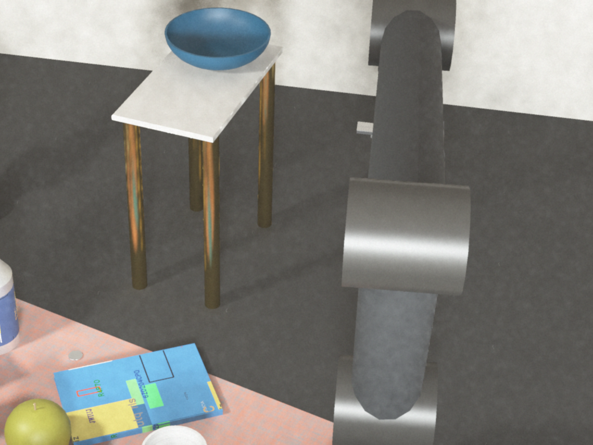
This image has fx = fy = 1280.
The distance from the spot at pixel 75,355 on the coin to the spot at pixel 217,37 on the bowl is 49 centimeters.
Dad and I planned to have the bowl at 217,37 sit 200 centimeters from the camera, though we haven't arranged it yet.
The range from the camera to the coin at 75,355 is 173 centimeters.
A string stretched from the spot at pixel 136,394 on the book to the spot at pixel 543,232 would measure 71 centimeters.
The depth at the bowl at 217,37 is 183 centimeters.
